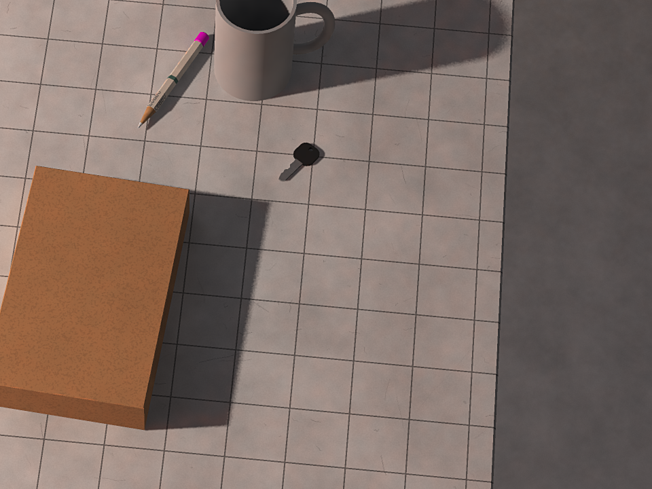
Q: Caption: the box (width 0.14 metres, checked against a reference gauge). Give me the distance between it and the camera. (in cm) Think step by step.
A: Actual size ≈ 14.0 cm (given)
Edge pixels: (7, 280), (167, 313)
Apparent size = √((167 - 7)² + (313 - 280)²) = 163 px
Focal length ≈ 2440 px
Distance from the camera = focal length × actual size / apparent size = 2440 × 14.0 / 163 = 209.6 cm
